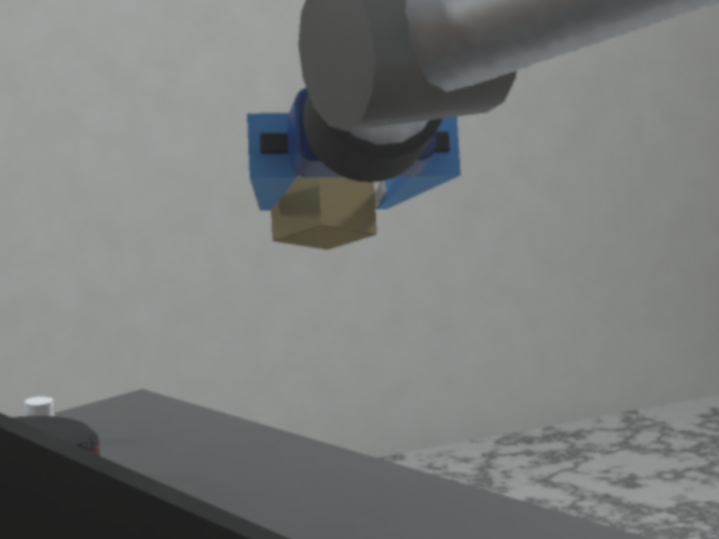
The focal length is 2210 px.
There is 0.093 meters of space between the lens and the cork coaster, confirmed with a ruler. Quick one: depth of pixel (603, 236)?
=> Approximately 4.358 meters
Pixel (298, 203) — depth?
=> Approximately 1.277 meters
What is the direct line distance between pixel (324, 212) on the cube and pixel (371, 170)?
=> Approximately 0.158 meters
